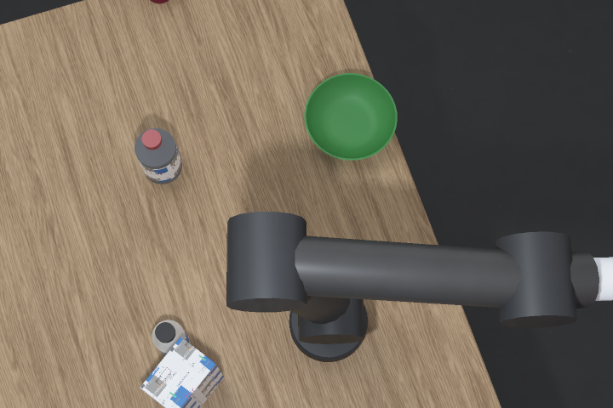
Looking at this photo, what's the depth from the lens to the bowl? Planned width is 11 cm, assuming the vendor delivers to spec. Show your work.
Real span: about 15.7 cm
Edge pixels: (305, 116), (397, 116)
Apparent span = 397 - 305 = 92 px
Focal length: about 1070 px
Distance from the camera = focal length * real span / apparent span = 1070 * 15.7 / 92 = 182.6 cm
